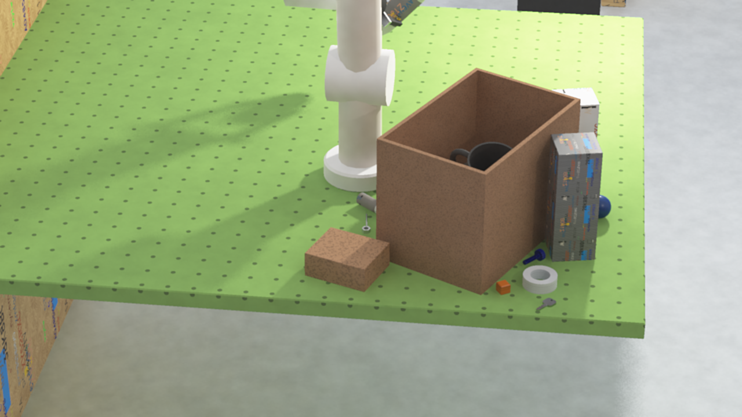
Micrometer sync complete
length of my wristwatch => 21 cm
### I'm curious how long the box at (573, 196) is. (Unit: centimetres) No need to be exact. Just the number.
21

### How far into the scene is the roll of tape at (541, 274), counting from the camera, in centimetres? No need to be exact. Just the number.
310

